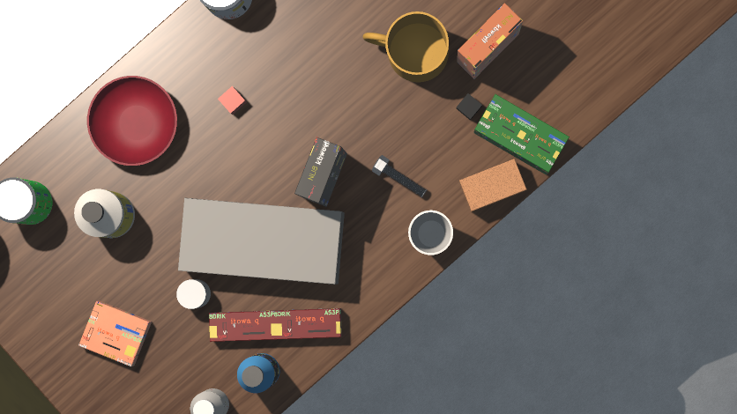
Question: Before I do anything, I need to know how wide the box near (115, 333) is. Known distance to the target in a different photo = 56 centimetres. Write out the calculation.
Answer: Distance from the camera ≈ 279.3 cm
Edge pixels: (87, 322), (142, 344)
Size in the image = √((142 - 87)² + (344 - 322)²) = 59 px
Focal length ≈ 1870 px
True size = distance from the camera × size in the image / focal length = 279.3 × 59 / 1870 = 8.8 cm
